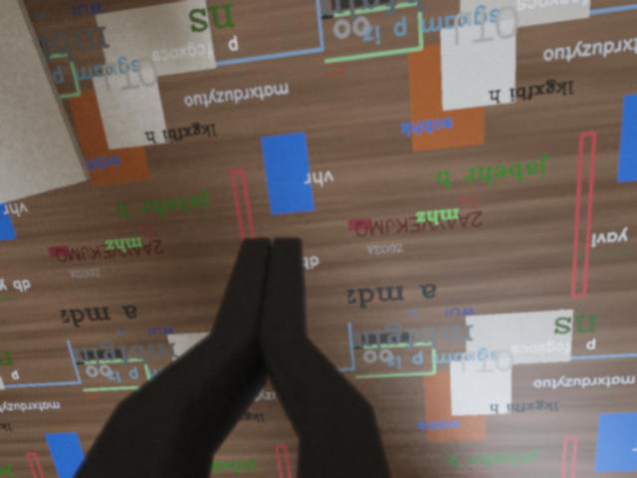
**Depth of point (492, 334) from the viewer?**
195 millimetres

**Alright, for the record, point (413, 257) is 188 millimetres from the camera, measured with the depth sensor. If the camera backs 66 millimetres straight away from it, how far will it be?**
254 millimetres

